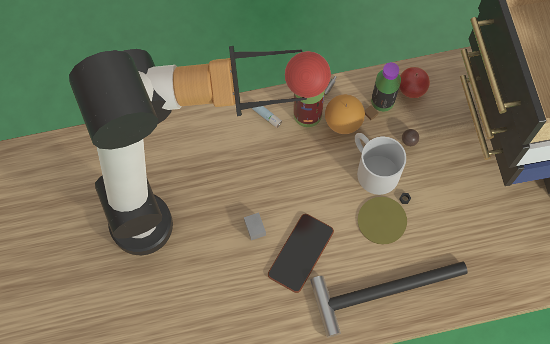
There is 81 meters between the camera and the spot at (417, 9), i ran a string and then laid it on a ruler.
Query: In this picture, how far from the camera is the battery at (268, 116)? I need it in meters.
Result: 1.59 meters
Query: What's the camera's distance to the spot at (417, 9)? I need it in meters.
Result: 81 meters can't be right. It looks like about 2.58 meters.
